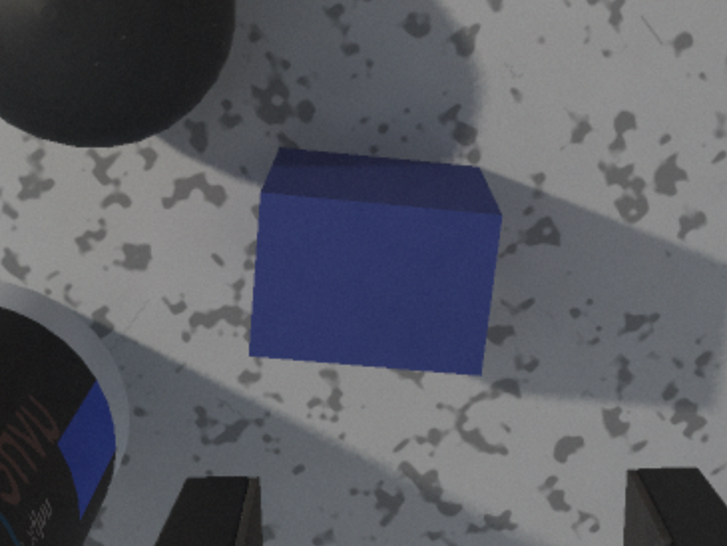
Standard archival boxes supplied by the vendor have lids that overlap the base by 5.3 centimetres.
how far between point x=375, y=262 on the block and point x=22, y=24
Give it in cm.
7.7

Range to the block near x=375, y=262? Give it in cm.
21.2

